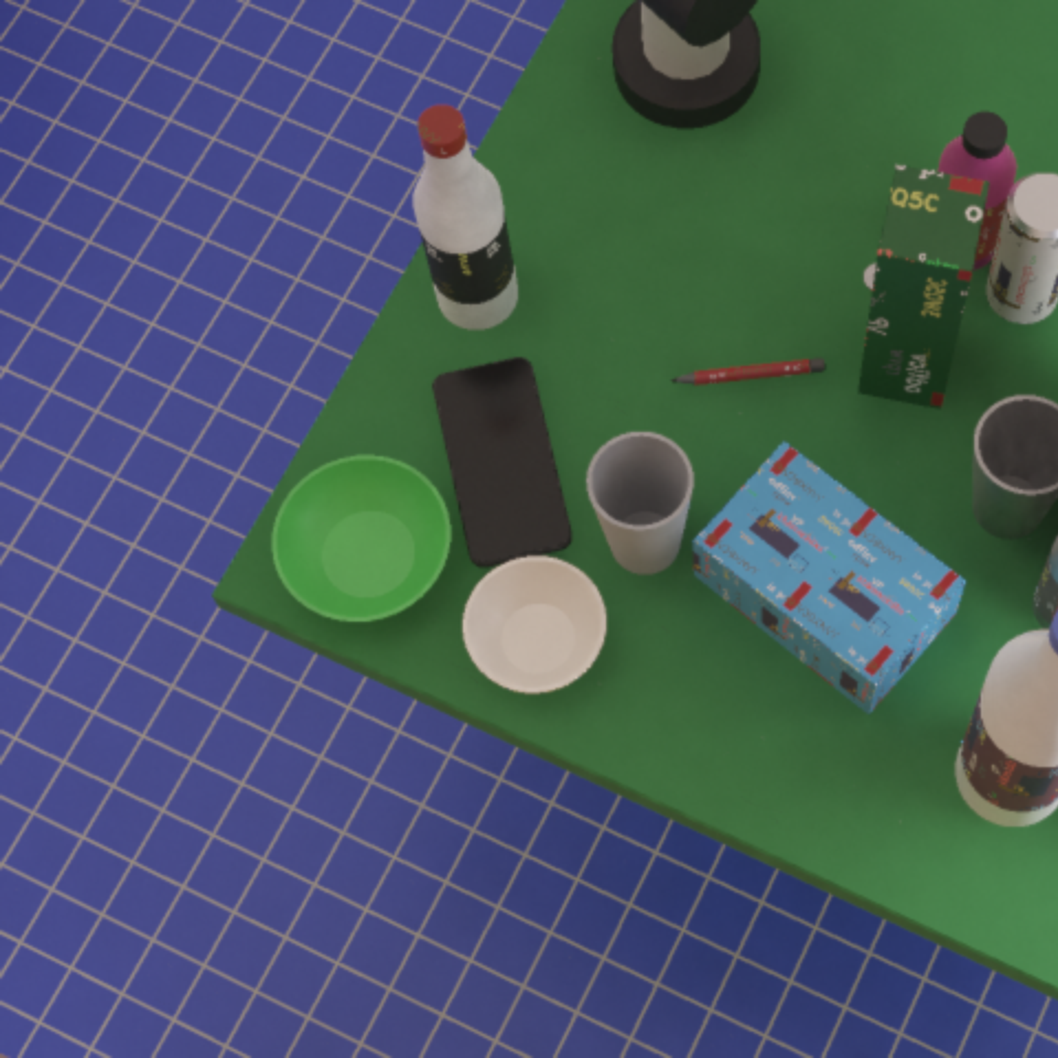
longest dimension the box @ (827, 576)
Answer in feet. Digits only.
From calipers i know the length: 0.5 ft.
0.5
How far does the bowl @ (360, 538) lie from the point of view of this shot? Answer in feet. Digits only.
4.7
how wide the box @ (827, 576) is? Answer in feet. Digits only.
0.3
